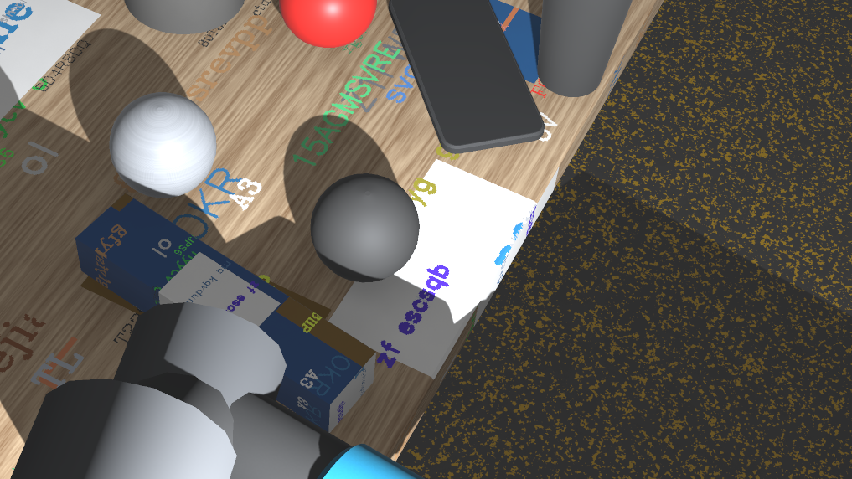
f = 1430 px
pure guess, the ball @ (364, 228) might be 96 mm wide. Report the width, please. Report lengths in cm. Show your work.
Depth ≈ 85.5 cm
Opposite edges: (311, 227), (419, 227)
Size in the image = 419 − 311 = 108 px
Actual size = depth × size in the image / focal length = 85.5 × 108 / 1430 = 6.5 cm
